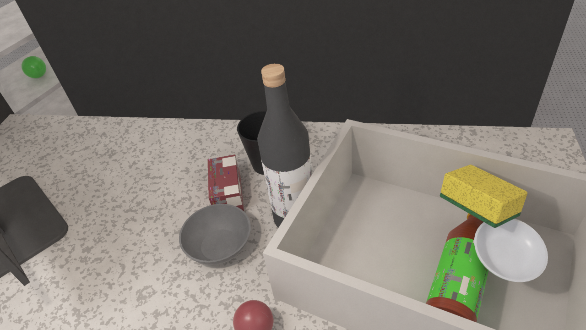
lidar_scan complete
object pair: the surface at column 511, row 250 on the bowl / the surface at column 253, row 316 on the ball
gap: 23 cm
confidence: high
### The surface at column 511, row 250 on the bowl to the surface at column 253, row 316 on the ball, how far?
No need to estimate: it's 23 cm.

